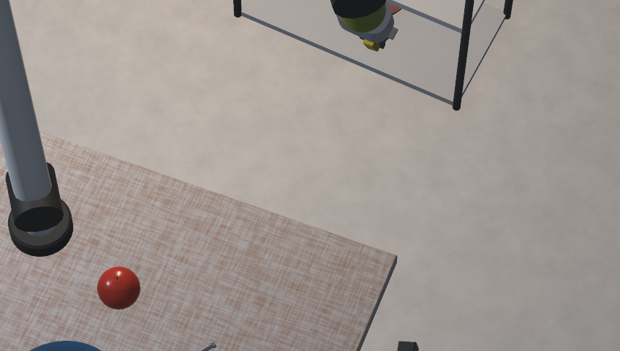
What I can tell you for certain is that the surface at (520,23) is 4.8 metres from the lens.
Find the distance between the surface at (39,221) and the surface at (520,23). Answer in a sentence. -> The Euclidean distance from the surface at (39,221) to the surface at (520,23) measures 1.71 metres.
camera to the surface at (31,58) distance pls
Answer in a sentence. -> The distance from the camera to the surface at (31,58) is 4.75 metres.
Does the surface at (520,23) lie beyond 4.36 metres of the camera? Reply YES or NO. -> YES
